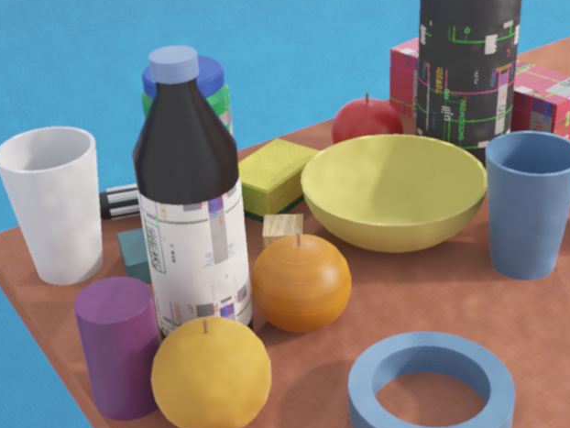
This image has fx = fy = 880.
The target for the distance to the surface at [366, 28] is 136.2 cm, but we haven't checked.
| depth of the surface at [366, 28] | 301.4 cm |
